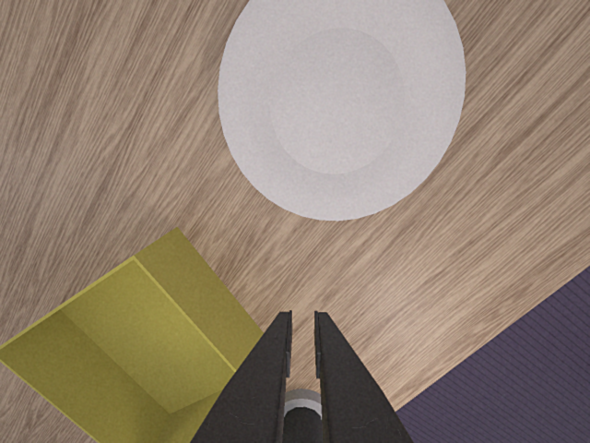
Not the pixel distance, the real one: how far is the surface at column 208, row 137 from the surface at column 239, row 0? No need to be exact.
14 cm

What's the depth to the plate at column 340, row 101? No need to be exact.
28 cm

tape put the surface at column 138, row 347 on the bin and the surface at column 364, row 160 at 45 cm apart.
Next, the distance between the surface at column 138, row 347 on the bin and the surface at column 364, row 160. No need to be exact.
45 cm

